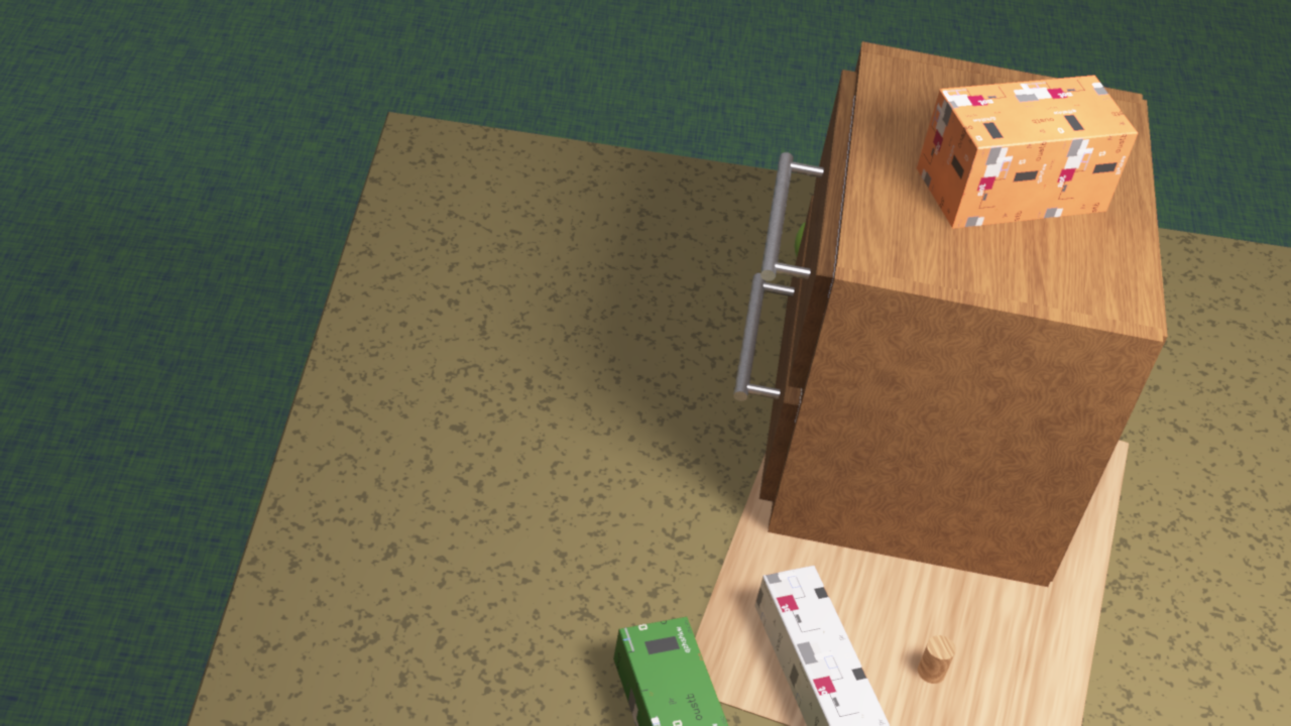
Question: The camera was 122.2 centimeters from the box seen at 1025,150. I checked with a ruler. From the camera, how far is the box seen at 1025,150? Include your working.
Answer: Distance from the camera = 122.2 cm (your figure)
Answer: 122.2 cm
